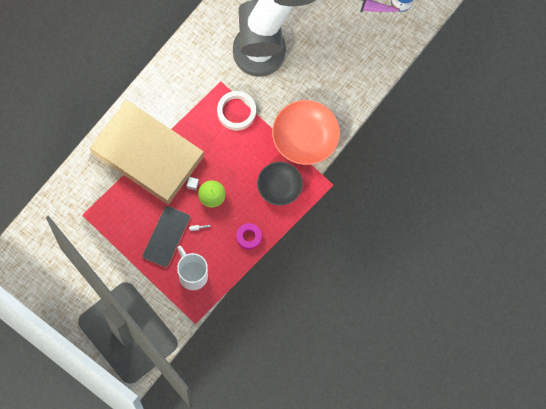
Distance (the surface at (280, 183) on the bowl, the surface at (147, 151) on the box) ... 1.2 feet
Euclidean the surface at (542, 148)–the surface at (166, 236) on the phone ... 4.5 feet
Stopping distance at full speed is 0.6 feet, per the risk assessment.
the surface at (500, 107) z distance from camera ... 15.4 feet
